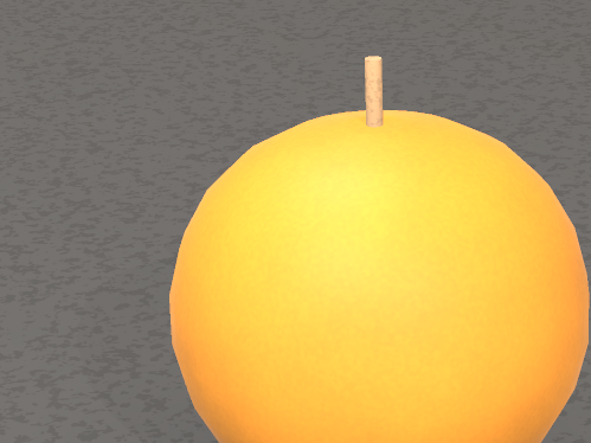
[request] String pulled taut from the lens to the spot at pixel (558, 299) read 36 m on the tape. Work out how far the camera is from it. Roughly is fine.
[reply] That 36 m doesn't fit this picture. I'd estimate 36 centimeters.
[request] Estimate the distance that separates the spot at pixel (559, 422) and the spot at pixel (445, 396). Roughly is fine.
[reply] 6 centimeters.
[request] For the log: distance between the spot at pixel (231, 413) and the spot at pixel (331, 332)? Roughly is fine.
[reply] 2 centimeters.
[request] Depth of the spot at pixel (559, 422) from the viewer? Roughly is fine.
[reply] 41 centimeters.
